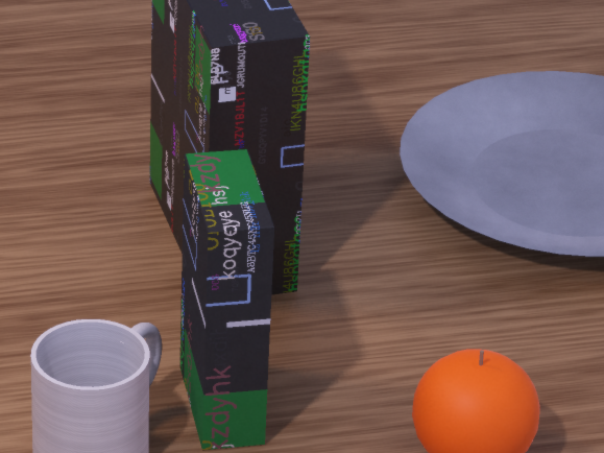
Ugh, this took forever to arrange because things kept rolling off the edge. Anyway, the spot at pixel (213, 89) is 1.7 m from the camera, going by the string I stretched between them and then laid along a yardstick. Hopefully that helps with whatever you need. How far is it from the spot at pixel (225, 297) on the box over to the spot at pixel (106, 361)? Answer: approx. 0.1 m
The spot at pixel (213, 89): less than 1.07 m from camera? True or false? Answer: false
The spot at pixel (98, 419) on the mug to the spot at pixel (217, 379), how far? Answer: approx. 0.09 m
